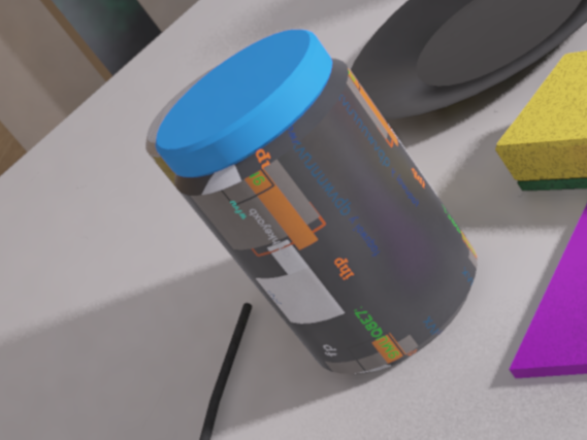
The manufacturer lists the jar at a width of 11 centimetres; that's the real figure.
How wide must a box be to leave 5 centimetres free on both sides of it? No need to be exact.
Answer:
21 centimetres.
